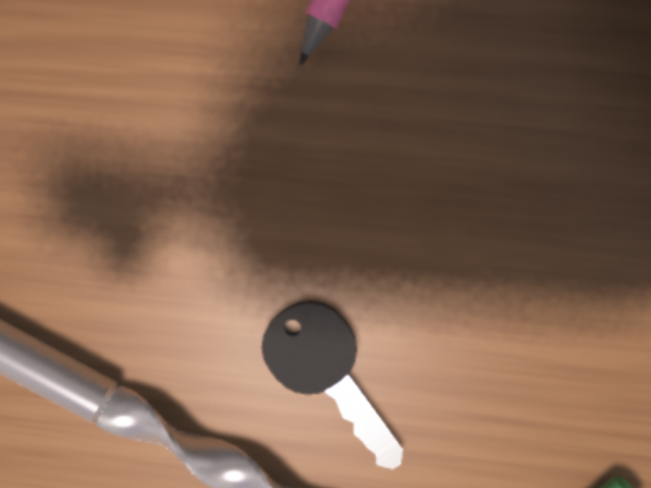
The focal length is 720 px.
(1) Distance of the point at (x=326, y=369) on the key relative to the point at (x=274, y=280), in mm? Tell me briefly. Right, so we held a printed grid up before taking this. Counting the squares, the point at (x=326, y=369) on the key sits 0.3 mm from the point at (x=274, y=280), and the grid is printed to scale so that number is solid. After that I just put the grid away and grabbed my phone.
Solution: 0.3 mm can't be right. It looks like about 24 mm.
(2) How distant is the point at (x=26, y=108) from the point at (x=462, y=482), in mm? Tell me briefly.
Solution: Approximately 137 mm.
